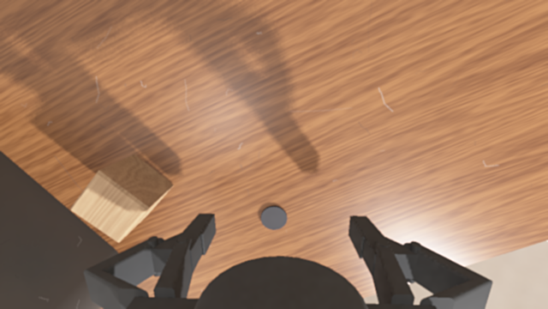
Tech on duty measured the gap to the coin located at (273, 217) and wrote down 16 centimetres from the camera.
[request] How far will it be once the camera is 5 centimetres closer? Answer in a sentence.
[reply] That comes to 11 centimetres.
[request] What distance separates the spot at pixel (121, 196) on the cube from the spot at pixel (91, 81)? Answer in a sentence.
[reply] The distance from the spot at pixel (121, 196) on the cube to the spot at pixel (91, 81) is 7.6 centimetres.
